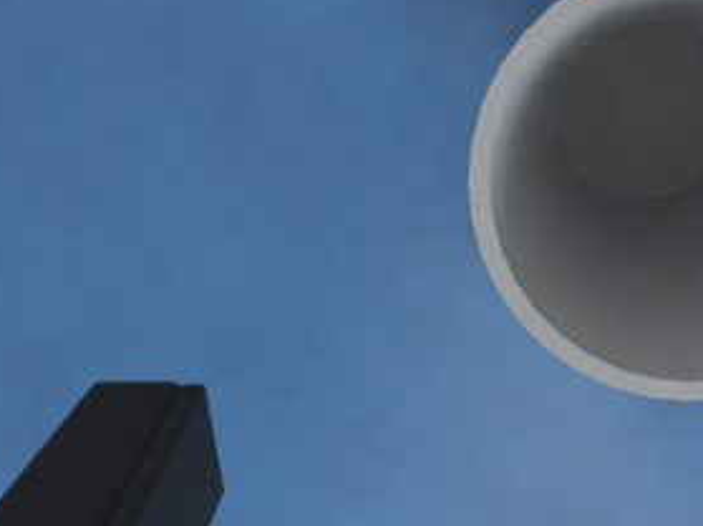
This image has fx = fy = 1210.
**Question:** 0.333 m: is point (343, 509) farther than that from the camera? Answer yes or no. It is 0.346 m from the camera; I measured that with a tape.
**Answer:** yes

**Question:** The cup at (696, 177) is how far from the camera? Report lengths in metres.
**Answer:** 0.305 m

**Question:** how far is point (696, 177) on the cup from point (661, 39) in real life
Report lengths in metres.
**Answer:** 0.037 m

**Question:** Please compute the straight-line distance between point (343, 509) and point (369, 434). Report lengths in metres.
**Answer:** 0.023 m

